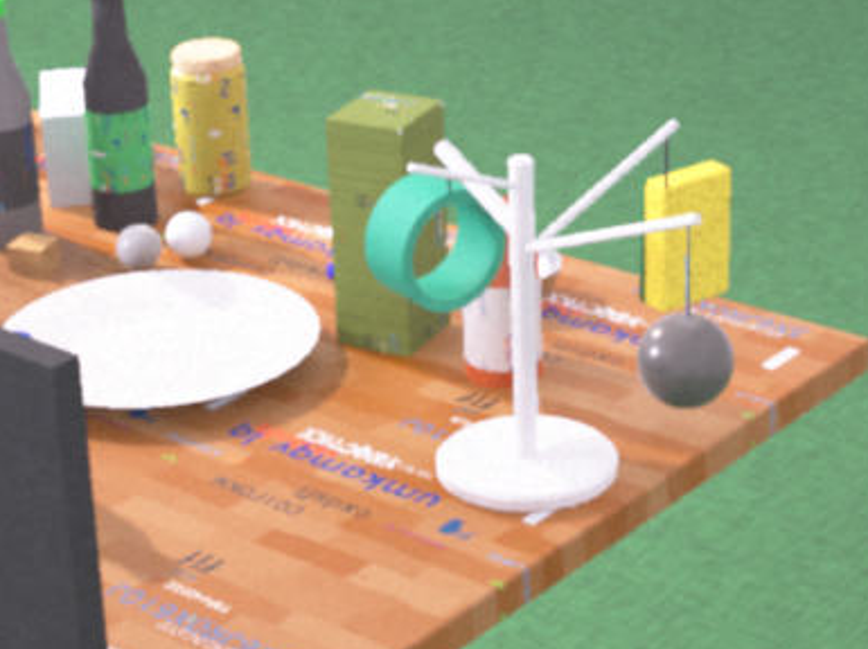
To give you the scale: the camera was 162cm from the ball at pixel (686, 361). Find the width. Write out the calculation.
Depth: about 162.0 cm (as stated)
Edges: (651, 326), (718, 393)
Size in the image = sqrt((718 - 651)^2 + (393 - 326)^2) = 95 px
Focal length: about 2520 px
Real size = depth * size in the image / focal length = 162.0 * 95 / 2520 = 6.1 cm
